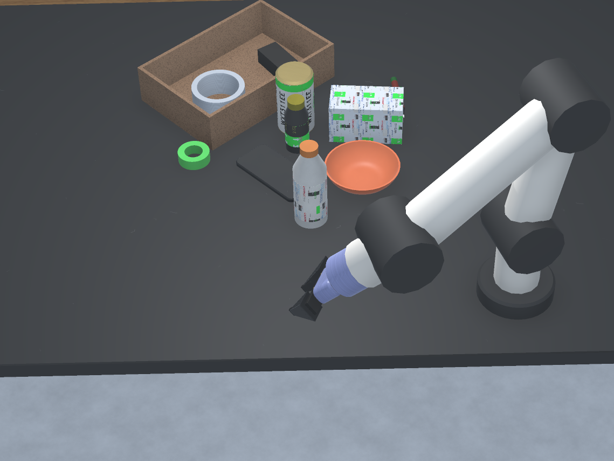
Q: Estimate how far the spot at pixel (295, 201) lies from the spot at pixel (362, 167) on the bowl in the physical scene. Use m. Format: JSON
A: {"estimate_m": 0.18}
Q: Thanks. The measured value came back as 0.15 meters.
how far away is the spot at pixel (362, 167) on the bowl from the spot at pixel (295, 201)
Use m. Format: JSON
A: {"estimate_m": 0.15}
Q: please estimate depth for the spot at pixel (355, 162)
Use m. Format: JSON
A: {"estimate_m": 2.05}
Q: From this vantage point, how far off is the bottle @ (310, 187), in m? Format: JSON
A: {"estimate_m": 1.9}
